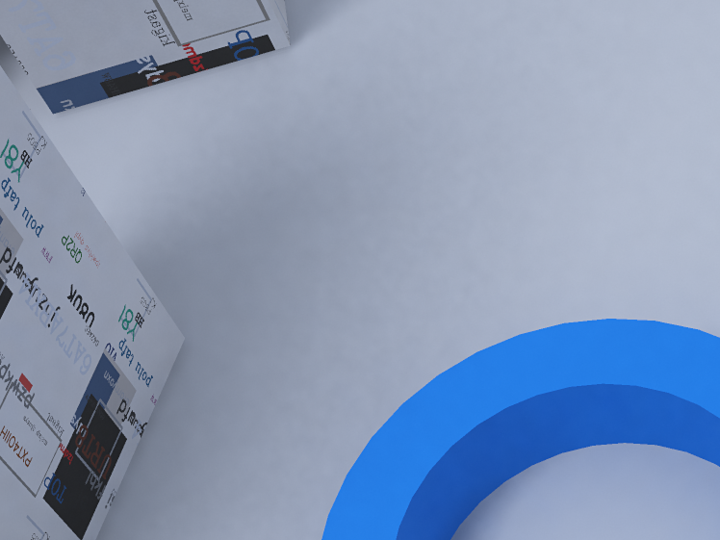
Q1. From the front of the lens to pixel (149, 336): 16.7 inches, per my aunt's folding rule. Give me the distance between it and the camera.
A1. 16.7 inches

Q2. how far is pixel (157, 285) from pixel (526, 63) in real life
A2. roughly 4 inches

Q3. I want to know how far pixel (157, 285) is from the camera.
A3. roughly 17.7 inches

